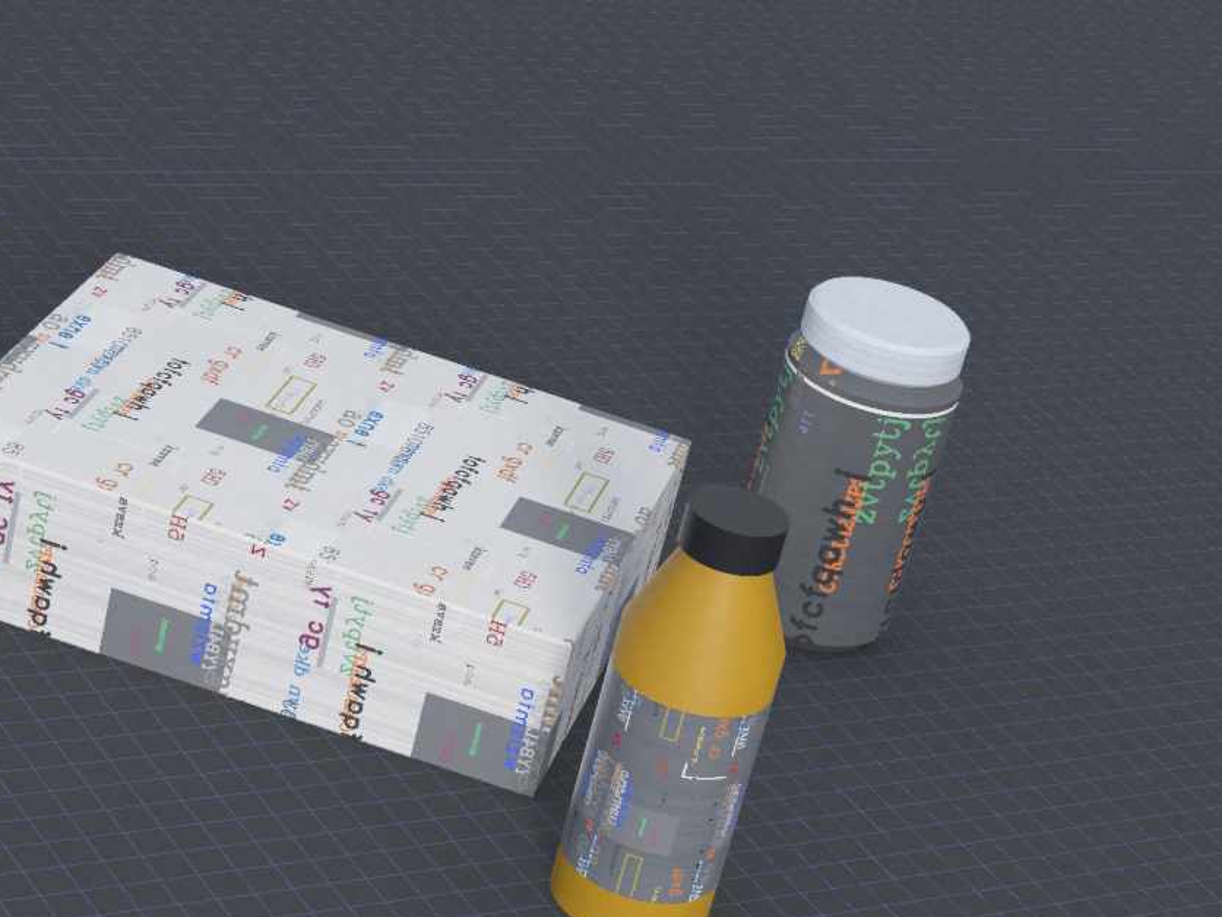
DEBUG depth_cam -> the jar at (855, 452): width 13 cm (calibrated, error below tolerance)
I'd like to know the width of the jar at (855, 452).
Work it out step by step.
Physical span ~ 13.0 cm (from the question)
There's nothing to calculate: the width is 13.0 cm.
